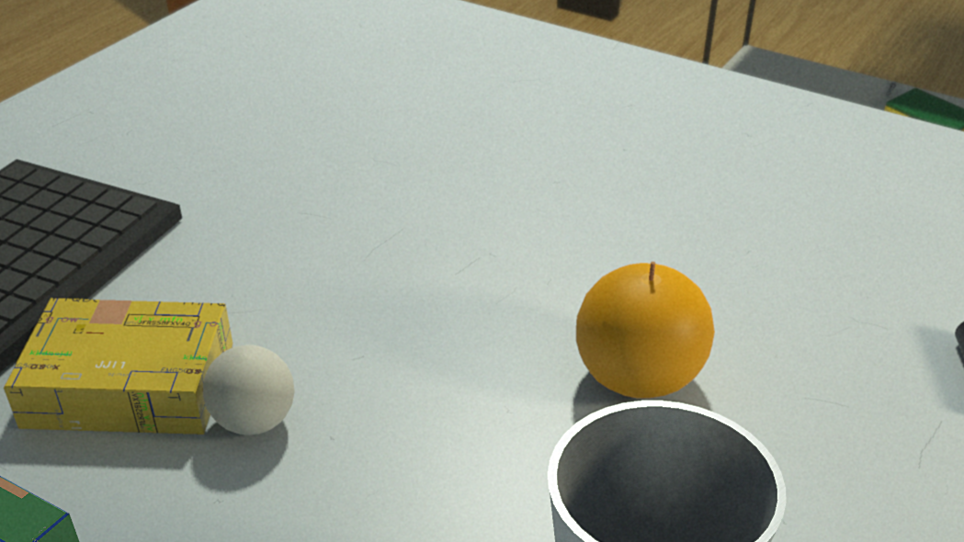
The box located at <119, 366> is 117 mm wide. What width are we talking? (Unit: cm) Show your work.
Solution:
Physical size = 11.7 cm (your figure)
There's nothing to calculate: the width is 11.7 cm.
